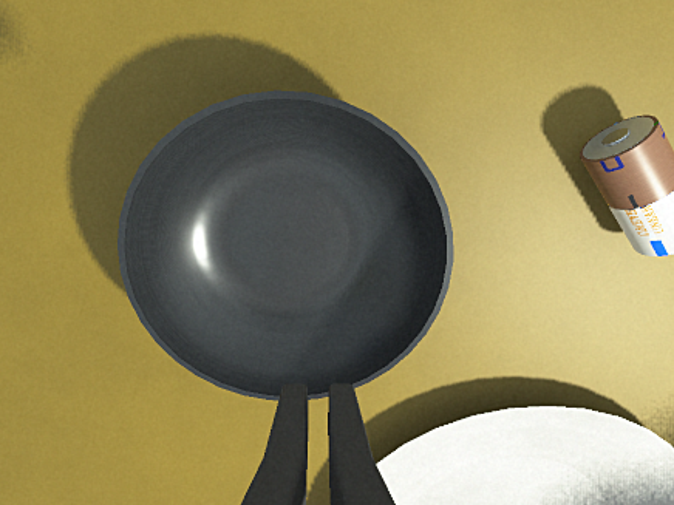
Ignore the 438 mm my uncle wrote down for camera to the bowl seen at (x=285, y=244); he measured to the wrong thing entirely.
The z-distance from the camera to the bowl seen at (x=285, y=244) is 246 mm.
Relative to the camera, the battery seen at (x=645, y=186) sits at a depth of 214 mm.
